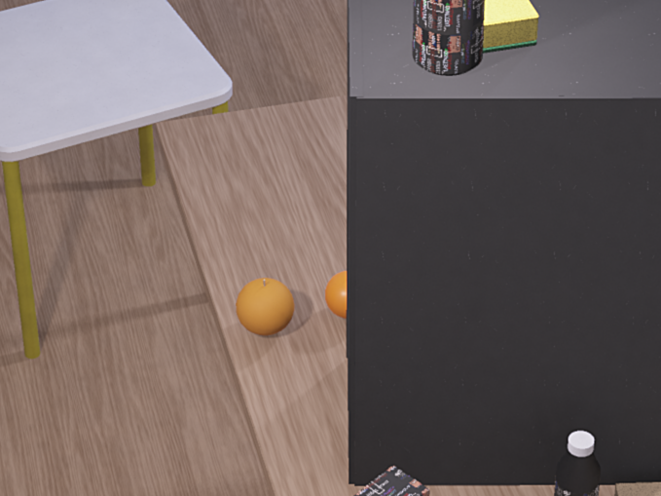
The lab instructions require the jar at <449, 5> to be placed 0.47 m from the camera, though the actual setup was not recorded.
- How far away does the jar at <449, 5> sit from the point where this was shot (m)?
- roughly 2.28 m
